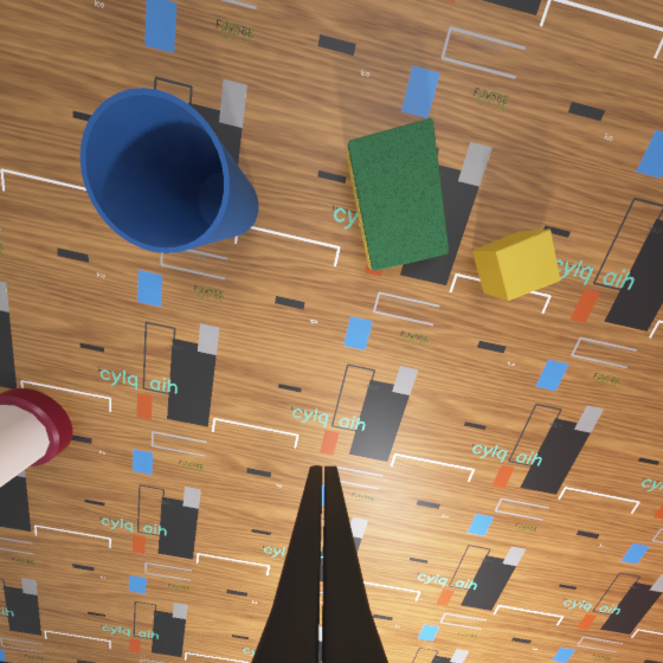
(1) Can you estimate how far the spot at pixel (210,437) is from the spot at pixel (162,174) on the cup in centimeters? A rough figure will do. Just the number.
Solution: 27
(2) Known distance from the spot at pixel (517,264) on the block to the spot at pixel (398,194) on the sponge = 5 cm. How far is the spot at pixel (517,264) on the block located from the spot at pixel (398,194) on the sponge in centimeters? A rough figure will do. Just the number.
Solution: 5
